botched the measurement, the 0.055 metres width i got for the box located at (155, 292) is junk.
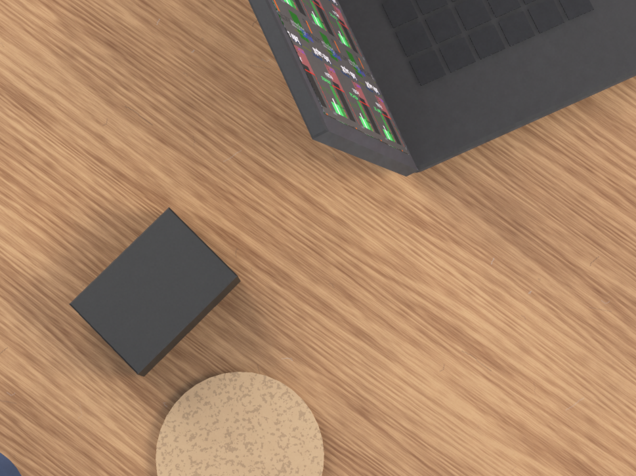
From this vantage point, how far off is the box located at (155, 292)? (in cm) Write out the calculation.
True size ~ 7.6 cm
Endpoints: (105, 341), (204, 243)
Size in the image = sqrt((204 - 105)**2 + (341 - 243)**2) = 139 px
Focal length ~ 1430 px
Distance from the camera = focal length * true size / size in the image = 1430 * 7.6 / 139 = 78.2 cm
